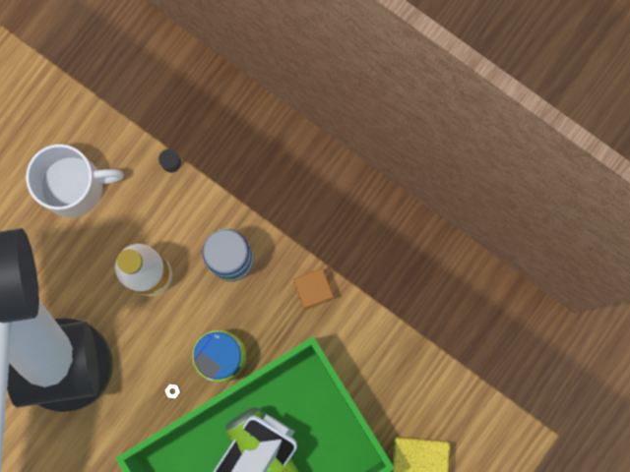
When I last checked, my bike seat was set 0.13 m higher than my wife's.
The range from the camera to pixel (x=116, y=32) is 2.76 m.
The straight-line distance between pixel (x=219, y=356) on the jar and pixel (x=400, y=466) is 0.29 m.
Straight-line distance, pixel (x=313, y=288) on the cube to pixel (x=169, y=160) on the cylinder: 0.26 m.
